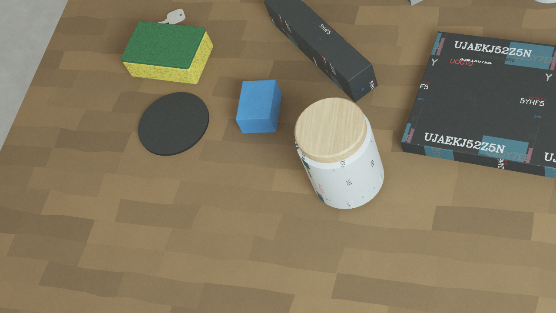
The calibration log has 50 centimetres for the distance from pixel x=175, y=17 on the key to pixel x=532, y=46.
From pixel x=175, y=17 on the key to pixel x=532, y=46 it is 50 centimetres.
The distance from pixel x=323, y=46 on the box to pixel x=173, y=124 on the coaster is 22 centimetres.
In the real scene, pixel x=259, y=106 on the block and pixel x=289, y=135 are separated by 5 centimetres, point to point.
